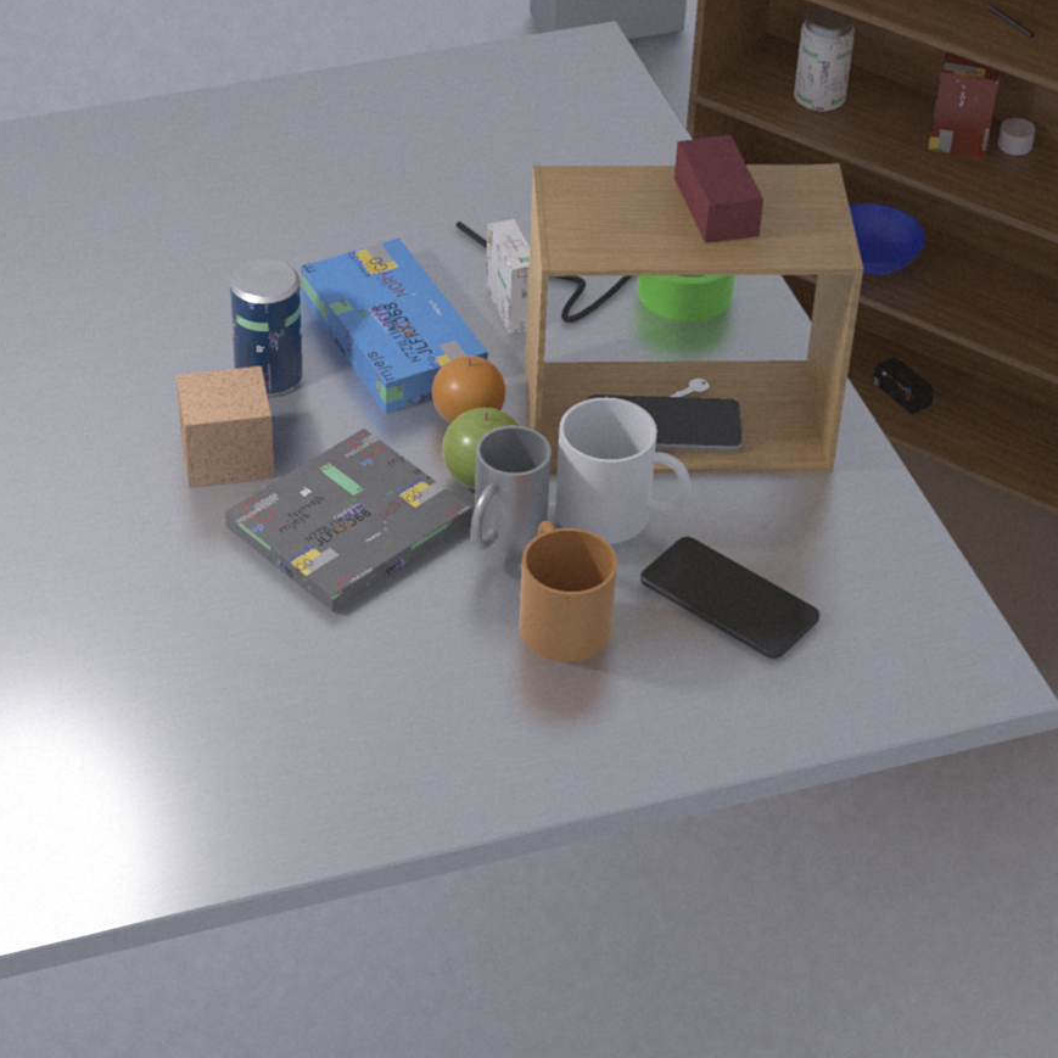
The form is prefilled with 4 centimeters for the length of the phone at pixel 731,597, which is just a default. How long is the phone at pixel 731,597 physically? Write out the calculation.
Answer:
Distance from the camera ≈ 235.7 cm
Endpoints: (659, 556), (800, 637)
Size in the image = √((800 - 659)² + (637 - 556)²) = 163 px
Focal length ≈ 2660 px
Real size = distance from the camera · size in the image / focal length = 235.7 · 163 / 2660 = 14.4 cm
